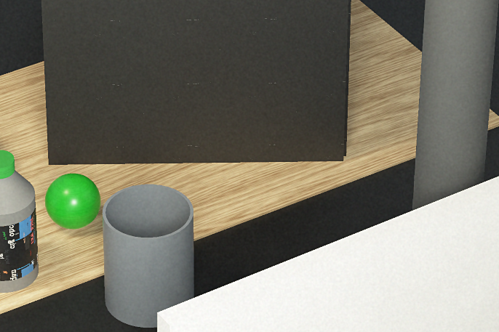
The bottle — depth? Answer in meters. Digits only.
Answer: 2.75
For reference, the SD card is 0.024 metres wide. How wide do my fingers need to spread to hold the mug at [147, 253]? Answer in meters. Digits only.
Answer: 0.09
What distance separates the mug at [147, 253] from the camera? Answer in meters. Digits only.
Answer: 2.7
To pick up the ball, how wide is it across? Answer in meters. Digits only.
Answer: 0.06
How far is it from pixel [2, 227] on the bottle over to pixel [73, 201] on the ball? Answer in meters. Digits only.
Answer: 0.12
